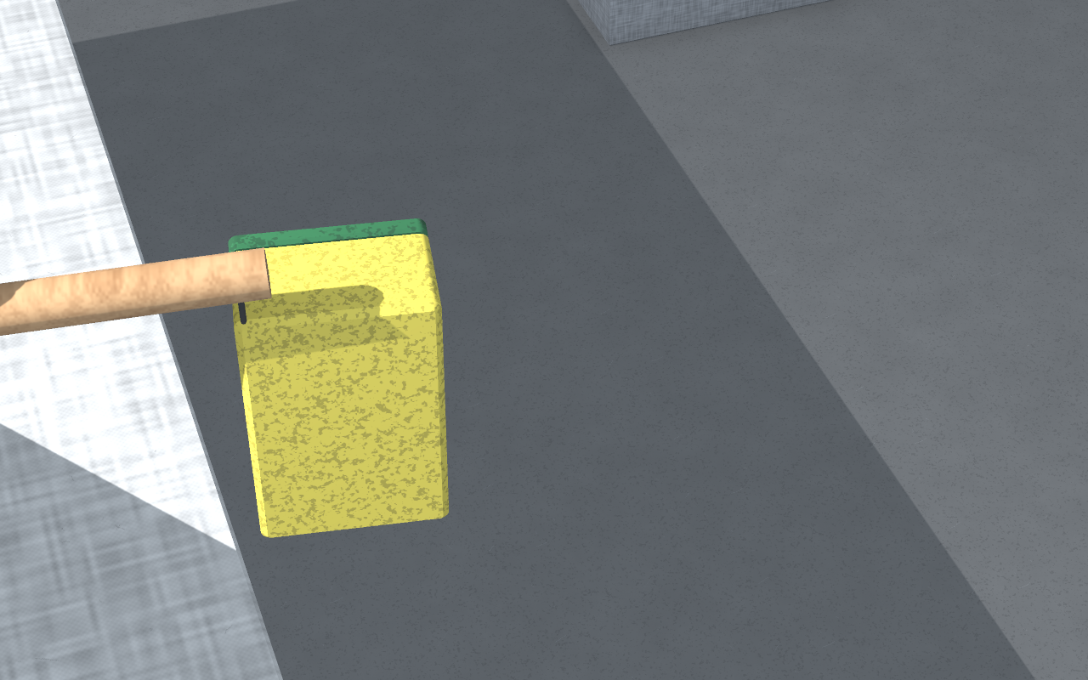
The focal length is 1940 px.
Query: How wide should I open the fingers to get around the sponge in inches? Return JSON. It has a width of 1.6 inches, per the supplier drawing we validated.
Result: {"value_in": 1.6}
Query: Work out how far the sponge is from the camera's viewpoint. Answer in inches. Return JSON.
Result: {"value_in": 15.4}
